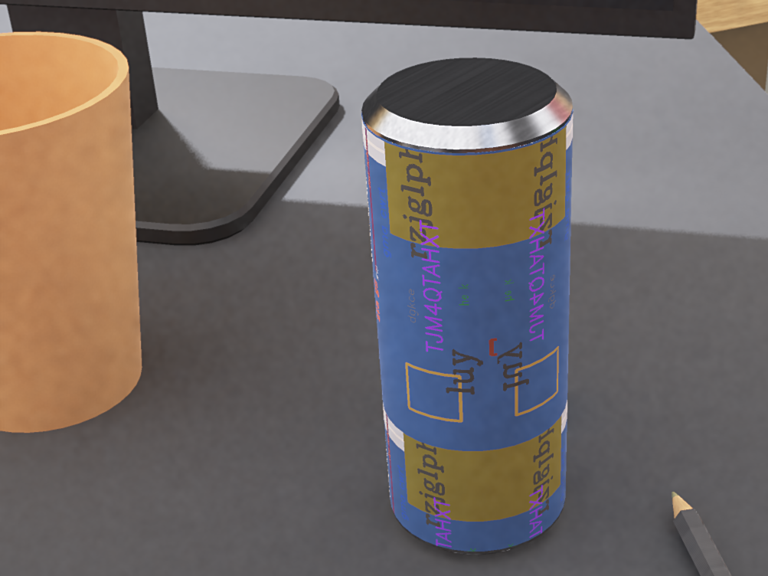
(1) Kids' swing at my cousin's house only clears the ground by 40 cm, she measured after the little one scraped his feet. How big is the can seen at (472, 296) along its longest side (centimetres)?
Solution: 14 cm
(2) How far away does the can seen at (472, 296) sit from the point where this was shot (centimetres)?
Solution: 33 cm
